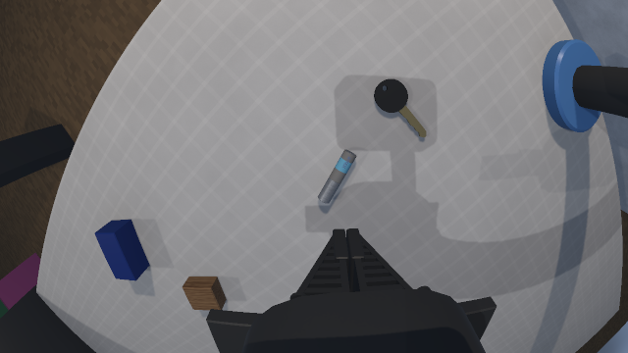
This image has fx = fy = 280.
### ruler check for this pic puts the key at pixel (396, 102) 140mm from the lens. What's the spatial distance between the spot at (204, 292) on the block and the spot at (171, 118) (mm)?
About 119mm

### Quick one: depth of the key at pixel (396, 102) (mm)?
140mm

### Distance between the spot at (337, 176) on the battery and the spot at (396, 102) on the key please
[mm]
About 52mm

